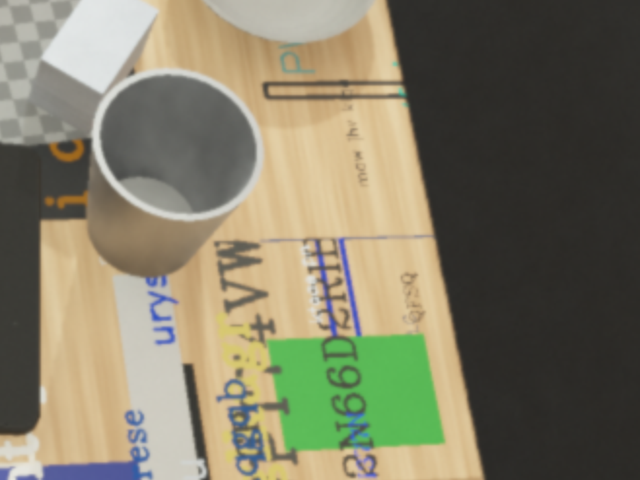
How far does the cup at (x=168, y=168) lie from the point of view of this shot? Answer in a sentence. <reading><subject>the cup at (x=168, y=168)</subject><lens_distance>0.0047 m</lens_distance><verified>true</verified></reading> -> It looks closer to 1.28 m, so I'd double-check that 0.0047 m.
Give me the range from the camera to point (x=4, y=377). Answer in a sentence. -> It's roughly 1.21 m from the lens.
